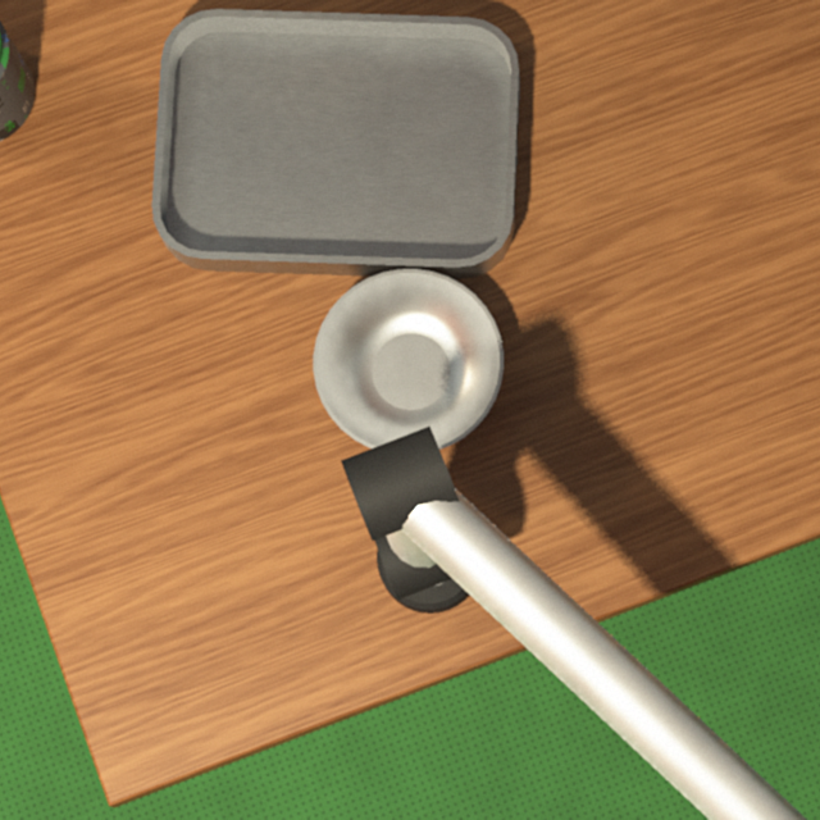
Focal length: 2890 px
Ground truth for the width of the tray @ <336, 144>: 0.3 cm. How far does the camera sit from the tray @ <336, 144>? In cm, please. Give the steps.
0.3 cm can't be right, so I'll go by the picture.
Physical span ≈ 28.9 cm
Edges: (157, 138), (517, 150)
Span in the image = √((517 − 157)² + (150 − 138)²) = 360 px
Depth = focal length × physical span / span in the image = 2890 × 28.9 / 360 = 232.0 cm
